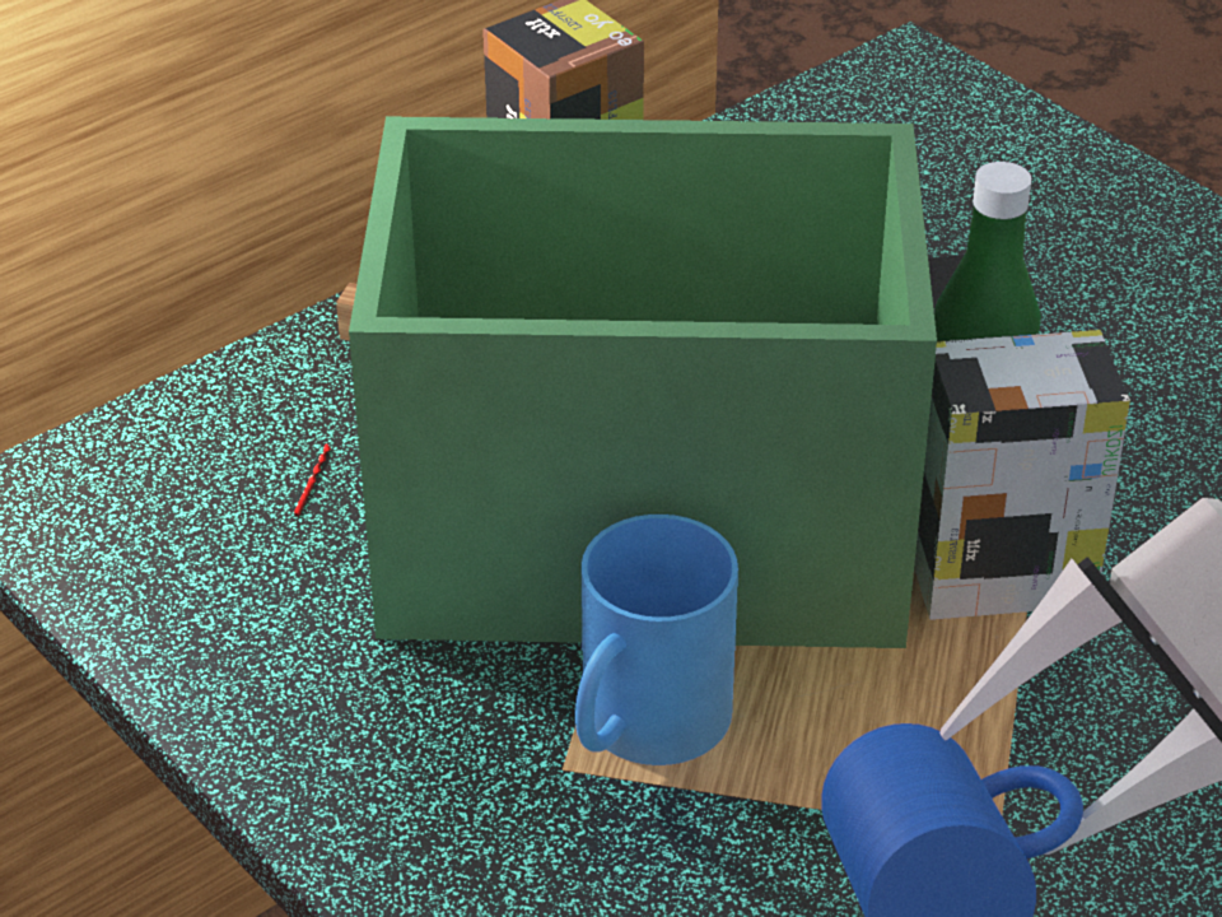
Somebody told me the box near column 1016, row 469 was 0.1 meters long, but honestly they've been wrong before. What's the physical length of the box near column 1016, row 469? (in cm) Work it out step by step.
Depth: about 144.0 cm
Edges: (1009, 612), (1036, 335)
Span in pixels = sqrt((1036 - 1009)^2 + (612 - 335)^2) = 278 px
Focal length: about 2570 px
Physical span = depth * span in pixels / focal length = 144.0 * 278 / 2570 = 15.6 cm
